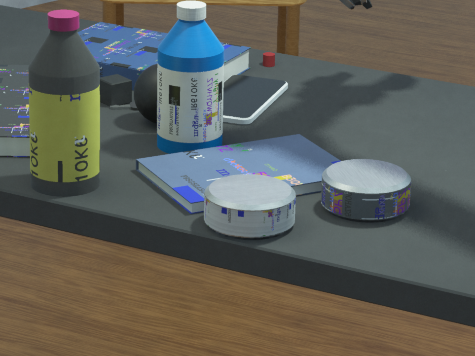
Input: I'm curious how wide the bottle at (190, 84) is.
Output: 0.07 m
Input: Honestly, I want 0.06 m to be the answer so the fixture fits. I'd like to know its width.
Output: 0.07 m
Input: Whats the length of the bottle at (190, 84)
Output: 0.15 m
